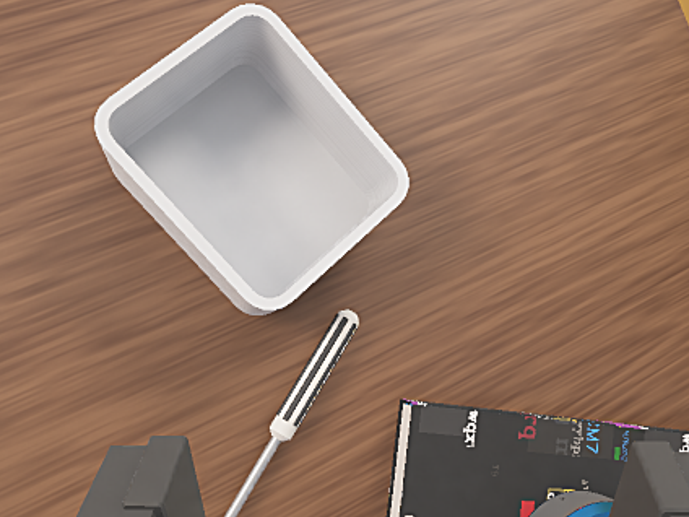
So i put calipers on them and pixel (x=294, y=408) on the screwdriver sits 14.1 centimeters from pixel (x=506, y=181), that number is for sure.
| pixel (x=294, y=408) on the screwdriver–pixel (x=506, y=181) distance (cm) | 14.1 |
